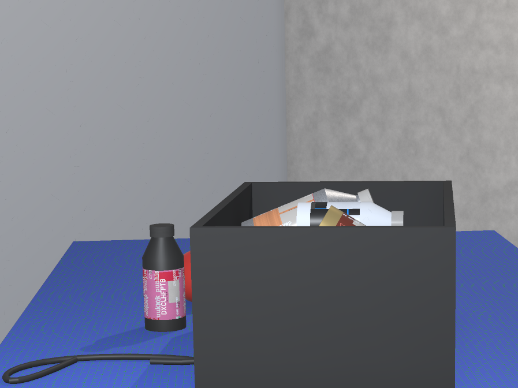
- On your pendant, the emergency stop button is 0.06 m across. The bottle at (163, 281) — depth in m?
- 1.58 m
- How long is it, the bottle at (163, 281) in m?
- 0.13 m
